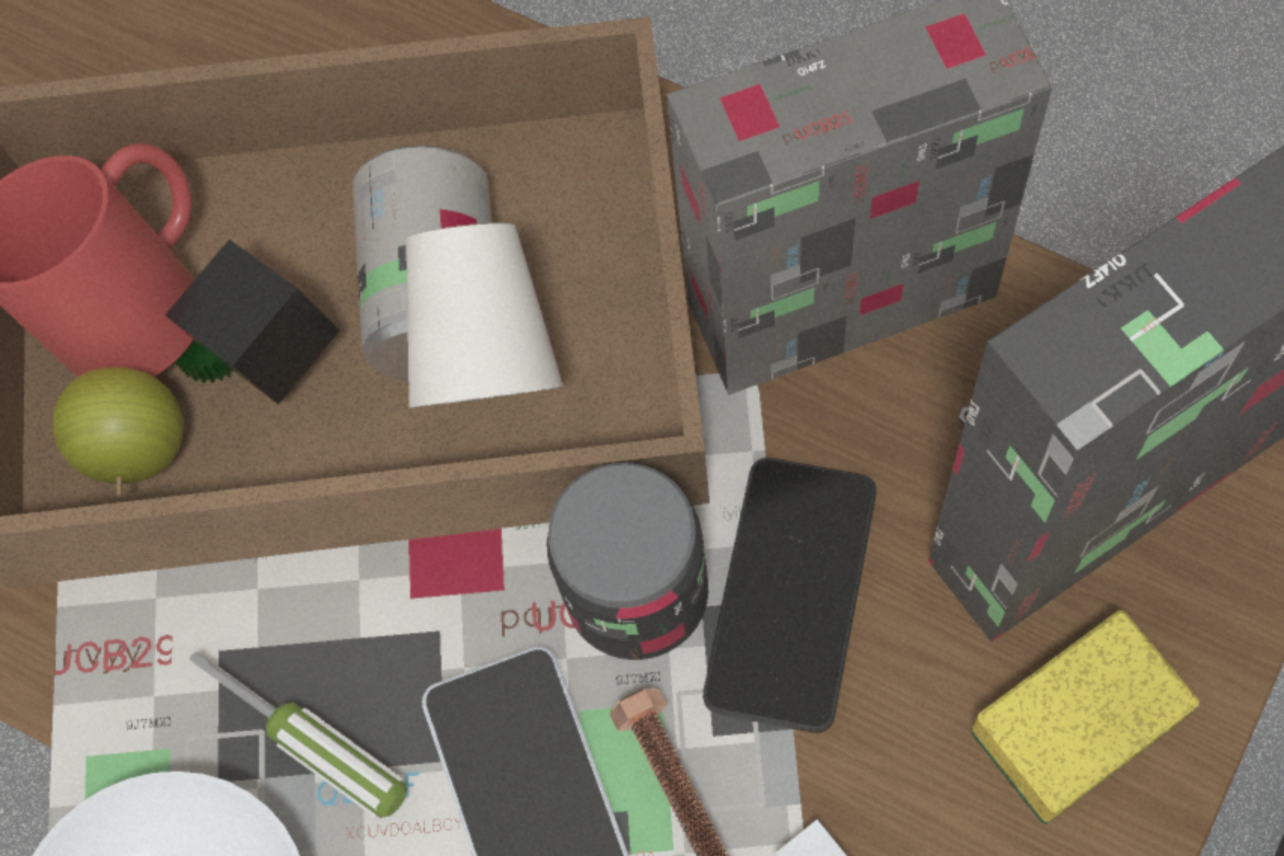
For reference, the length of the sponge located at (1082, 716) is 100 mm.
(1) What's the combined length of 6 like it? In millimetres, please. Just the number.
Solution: 600
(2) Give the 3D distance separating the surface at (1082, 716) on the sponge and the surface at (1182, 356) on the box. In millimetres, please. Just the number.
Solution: 247
